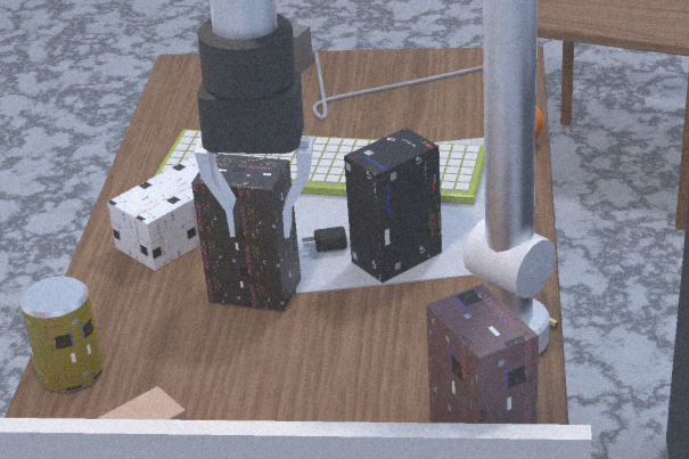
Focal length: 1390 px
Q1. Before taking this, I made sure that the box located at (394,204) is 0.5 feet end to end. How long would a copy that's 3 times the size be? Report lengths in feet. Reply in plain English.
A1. That would be 1.5 feet.

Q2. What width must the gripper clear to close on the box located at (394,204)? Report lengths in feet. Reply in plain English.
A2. 0.3 feet

